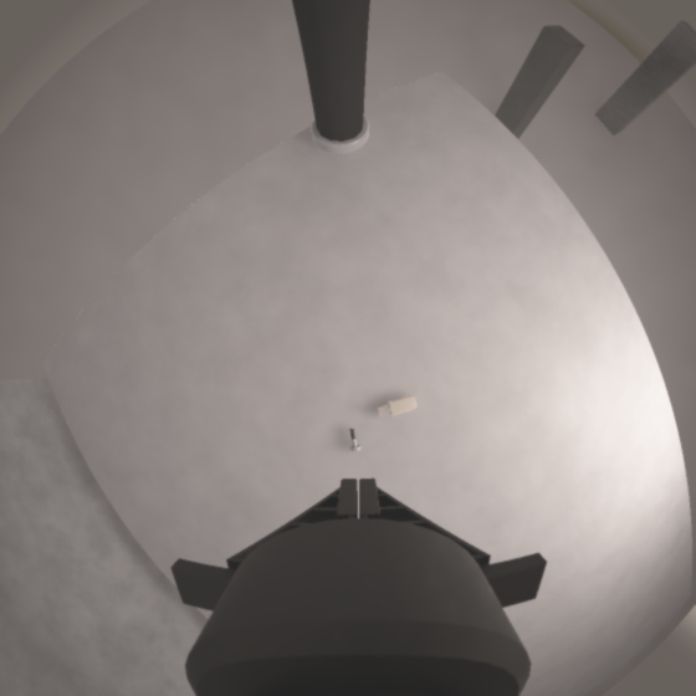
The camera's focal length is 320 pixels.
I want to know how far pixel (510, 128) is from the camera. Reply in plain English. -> Looks like 1.077 metres.
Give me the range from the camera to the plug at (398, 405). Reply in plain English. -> Depth: 0.386 metres.
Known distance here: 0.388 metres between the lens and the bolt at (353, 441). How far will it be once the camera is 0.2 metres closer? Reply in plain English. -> That would be 0.188 metres.
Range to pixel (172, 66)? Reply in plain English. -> 1.312 metres from the camera.
